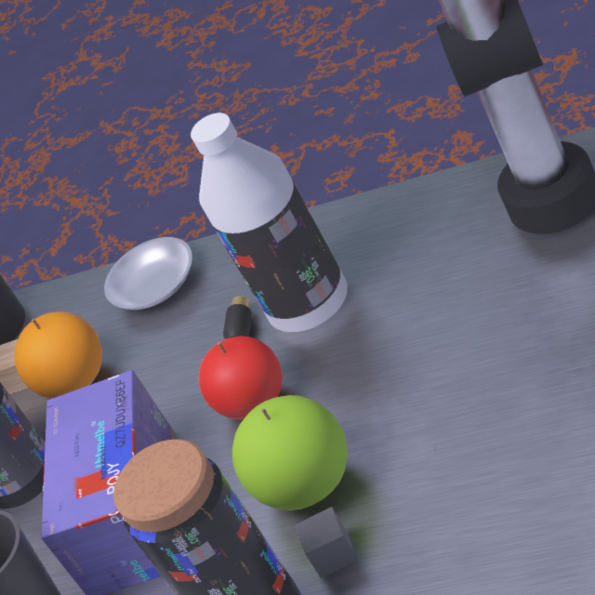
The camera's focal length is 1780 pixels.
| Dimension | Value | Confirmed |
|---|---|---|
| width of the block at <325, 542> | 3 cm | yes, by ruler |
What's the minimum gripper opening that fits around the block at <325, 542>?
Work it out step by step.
Actual size = 3.0 cm, as given
No estimate is needed, so the answer is 3.0 cm.
